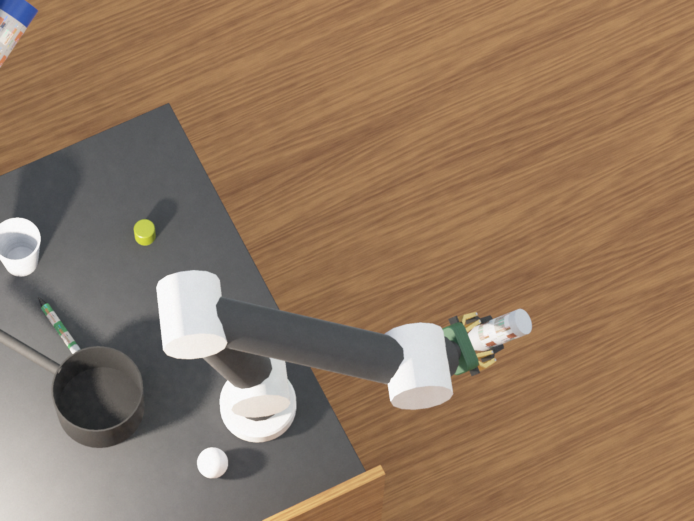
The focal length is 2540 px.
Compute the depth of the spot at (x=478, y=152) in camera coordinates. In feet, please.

19.1 ft.

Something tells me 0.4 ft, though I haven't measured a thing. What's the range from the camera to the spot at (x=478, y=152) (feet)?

Depth: 19.1 ft.

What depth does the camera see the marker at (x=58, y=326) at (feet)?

15.9 ft from the camera.

